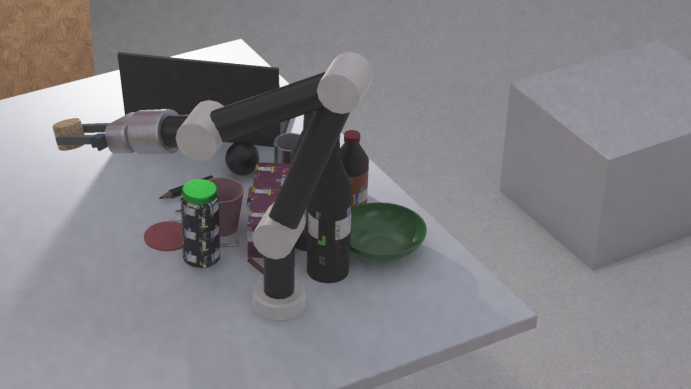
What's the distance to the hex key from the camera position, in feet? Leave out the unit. 9.7
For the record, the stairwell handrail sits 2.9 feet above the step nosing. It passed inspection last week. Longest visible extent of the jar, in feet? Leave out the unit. 0.5
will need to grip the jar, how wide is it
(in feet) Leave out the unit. 0.2
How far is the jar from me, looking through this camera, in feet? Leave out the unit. 9.3
